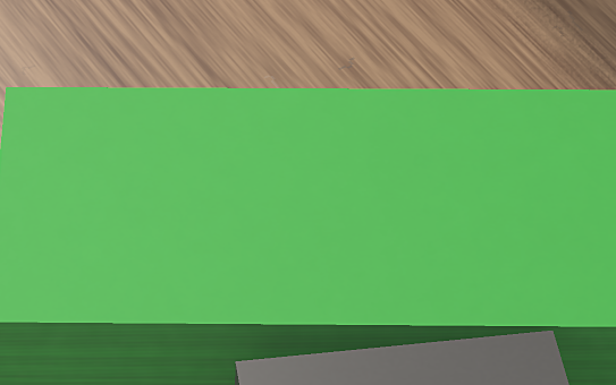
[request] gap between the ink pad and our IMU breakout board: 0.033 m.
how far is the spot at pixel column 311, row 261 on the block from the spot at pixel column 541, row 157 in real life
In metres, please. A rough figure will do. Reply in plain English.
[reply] It's about 0.04 m.
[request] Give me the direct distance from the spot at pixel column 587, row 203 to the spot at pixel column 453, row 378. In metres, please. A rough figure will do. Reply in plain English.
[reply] Somewhere around 0.04 m.
